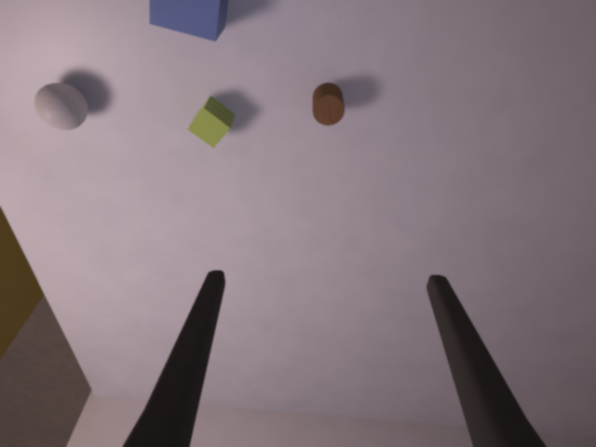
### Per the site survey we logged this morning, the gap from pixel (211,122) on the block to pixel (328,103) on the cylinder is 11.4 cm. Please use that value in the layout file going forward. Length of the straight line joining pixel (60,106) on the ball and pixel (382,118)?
31.1 cm

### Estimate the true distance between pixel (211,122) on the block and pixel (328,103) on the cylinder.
11.4 cm

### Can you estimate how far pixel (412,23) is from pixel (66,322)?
69.1 cm

